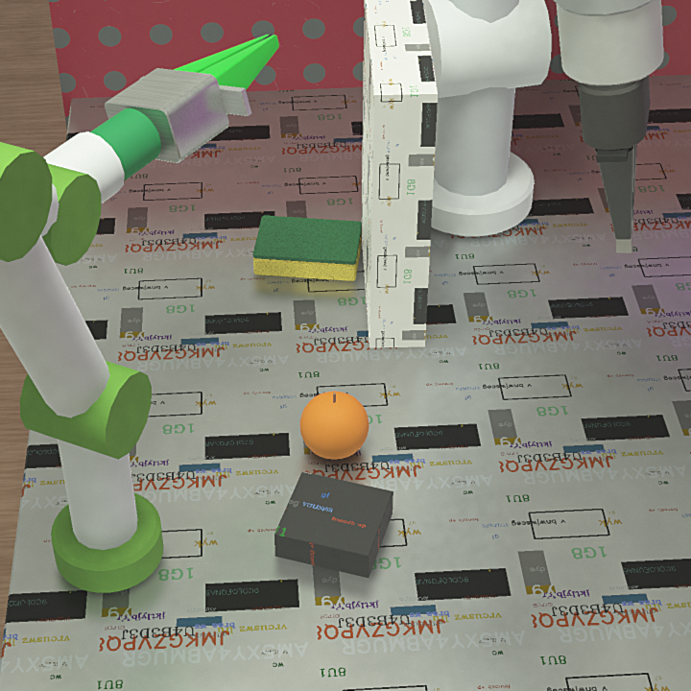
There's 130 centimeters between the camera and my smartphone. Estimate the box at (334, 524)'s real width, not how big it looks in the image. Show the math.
Distance ≈ 121.8 cm
Edge pixels: (284, 512), (383, 535)
Size in pixels = √((383 − 284)² + (535 − 512)²) = 102 px
Focal length ≈ 1480 px
Real size = distance × size in pixels ÷ focal length = 121.8 × 102 ÷ 1480 = 8.4 cm
